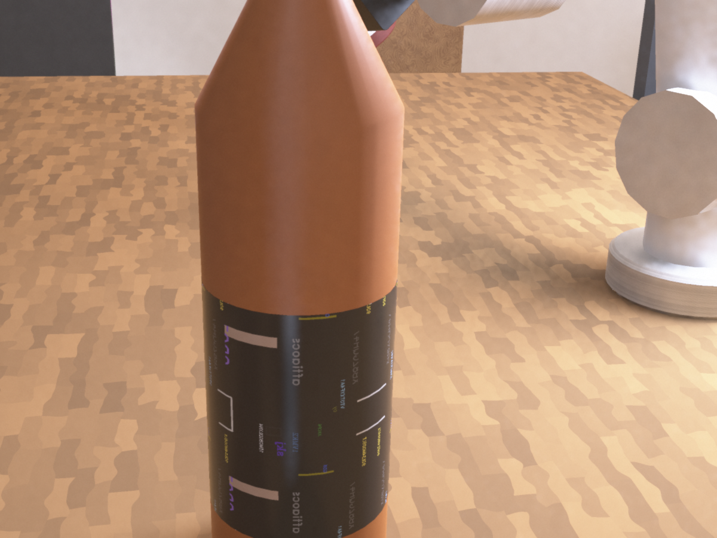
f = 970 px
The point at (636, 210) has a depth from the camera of 102.4 cm.
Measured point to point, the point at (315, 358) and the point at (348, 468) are 6 cm apart.
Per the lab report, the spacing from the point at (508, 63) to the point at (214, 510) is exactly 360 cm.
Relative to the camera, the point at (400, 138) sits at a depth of 42.2 cm.
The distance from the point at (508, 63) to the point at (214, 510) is 360 cm.
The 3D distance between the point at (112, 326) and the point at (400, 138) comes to 42.1 cm.
